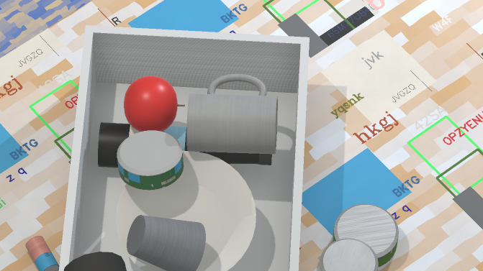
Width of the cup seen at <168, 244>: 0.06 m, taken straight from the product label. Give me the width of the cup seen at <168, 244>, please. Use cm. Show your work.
Real span = 6.0 cm (from the question)
Answer: 6.0 cm
